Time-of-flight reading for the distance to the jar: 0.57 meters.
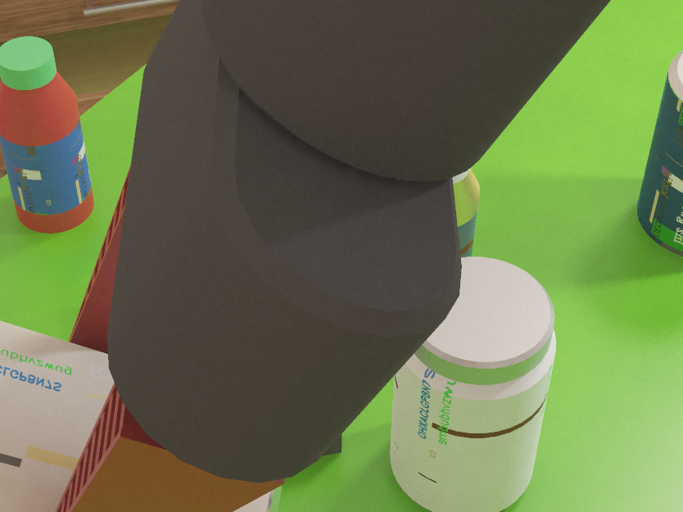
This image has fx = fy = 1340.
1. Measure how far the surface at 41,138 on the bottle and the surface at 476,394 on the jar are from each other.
0.295 meters.
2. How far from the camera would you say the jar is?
0.57 meters.
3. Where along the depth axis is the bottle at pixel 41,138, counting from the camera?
0.723 meters.
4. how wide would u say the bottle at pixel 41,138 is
0.044 meters.
